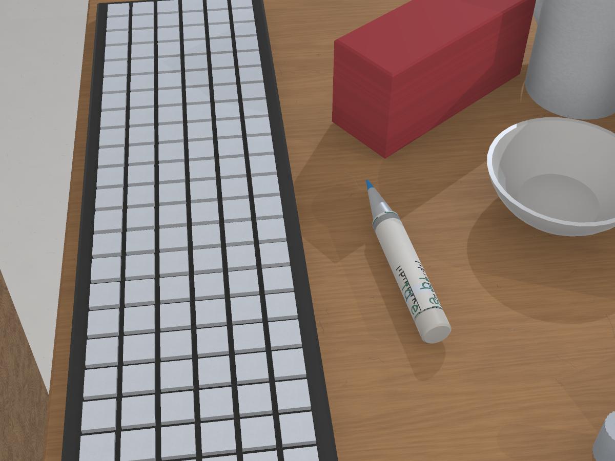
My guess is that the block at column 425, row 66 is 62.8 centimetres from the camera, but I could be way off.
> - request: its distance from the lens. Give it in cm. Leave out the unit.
54.7
